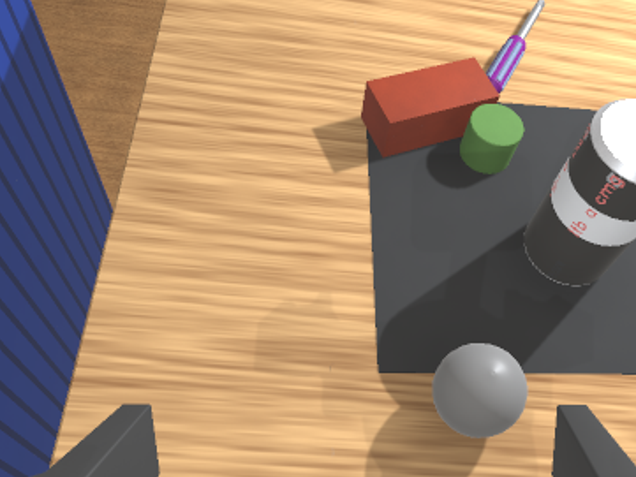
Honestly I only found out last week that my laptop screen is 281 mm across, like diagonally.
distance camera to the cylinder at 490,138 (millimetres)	471
